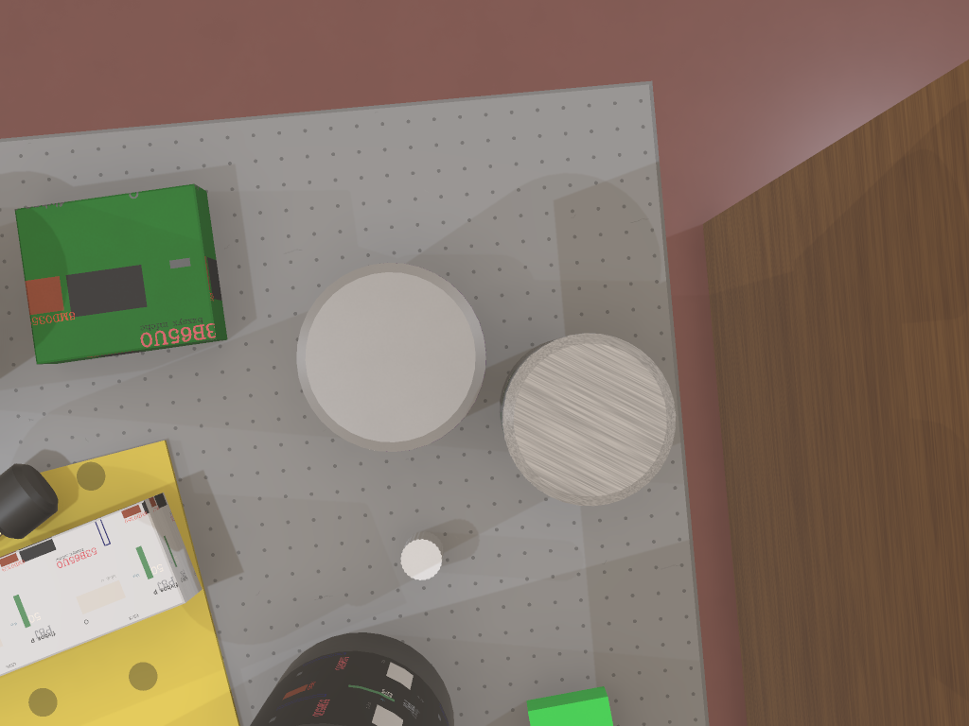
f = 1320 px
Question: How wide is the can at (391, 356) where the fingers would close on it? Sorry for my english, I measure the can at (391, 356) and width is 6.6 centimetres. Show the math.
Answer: Actual span ≈ 6.6 cm (from the question)
No estimate is needed, so the answer is 6.6 cm.
